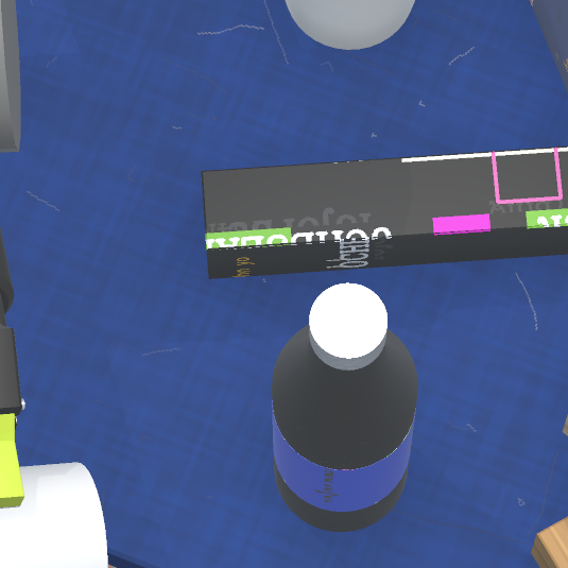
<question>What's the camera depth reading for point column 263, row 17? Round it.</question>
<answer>~1.5 m</answer>
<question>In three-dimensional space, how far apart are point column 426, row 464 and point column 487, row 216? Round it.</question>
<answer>~0.1 m</answer>
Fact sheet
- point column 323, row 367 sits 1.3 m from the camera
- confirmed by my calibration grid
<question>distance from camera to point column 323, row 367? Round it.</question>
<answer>1.3 m</answer>
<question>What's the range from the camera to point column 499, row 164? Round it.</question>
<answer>~1.5 m</answer>
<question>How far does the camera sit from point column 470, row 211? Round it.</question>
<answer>~1.5 m</answer>
